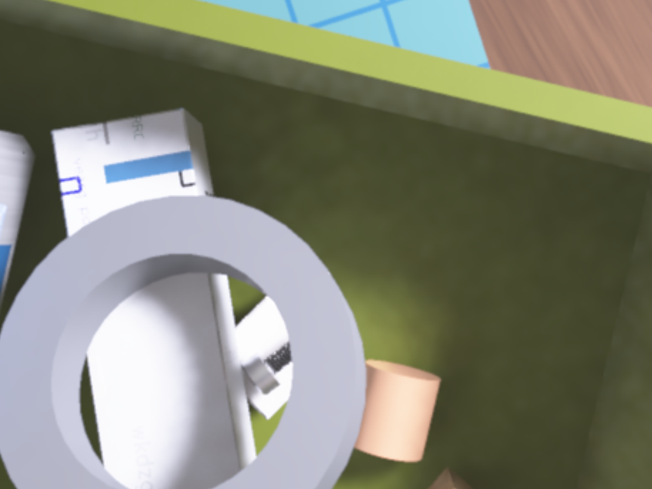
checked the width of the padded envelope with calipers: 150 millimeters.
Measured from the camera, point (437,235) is 467 millimeters away.
